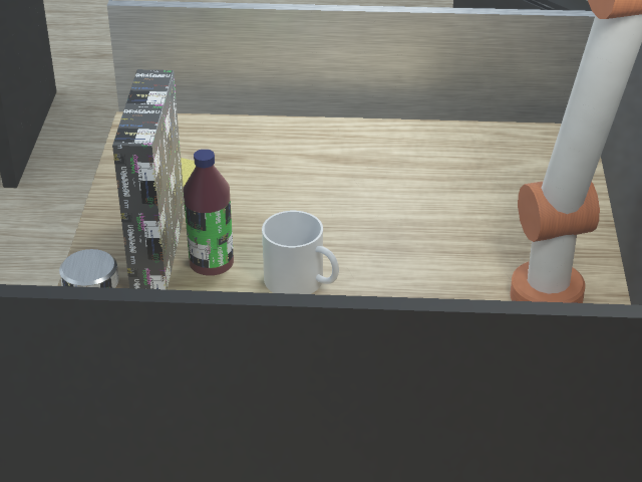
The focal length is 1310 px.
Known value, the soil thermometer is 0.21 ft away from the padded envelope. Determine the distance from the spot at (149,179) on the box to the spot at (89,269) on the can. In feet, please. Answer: 0.7
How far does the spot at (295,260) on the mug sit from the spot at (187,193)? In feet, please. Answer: 0.6
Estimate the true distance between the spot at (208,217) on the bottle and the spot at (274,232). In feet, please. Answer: 0.4
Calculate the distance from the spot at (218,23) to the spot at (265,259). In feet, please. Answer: 1.9
